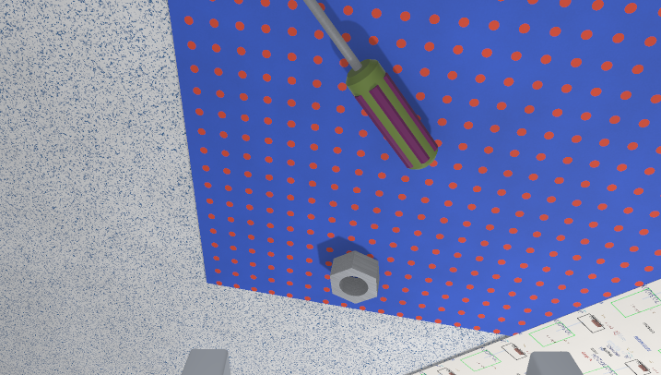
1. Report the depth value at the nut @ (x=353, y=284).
The depth is 0.392 meters.
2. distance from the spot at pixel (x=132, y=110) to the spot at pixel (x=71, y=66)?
They're about 0.043 meters apart.
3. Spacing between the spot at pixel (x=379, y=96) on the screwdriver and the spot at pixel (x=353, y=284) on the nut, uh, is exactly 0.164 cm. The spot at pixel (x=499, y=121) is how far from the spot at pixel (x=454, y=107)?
Roughly 0.026 meters in a straight line.
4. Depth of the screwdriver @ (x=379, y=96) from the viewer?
Roughly 0.278 meters from the viewpoint.
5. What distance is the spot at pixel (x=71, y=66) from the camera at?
It's roughly 0.324 meters from the lens.
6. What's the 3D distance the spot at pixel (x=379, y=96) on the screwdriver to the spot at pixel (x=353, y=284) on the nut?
About 0.164 meters, going by the photo. Is 0.164 cm a typo?
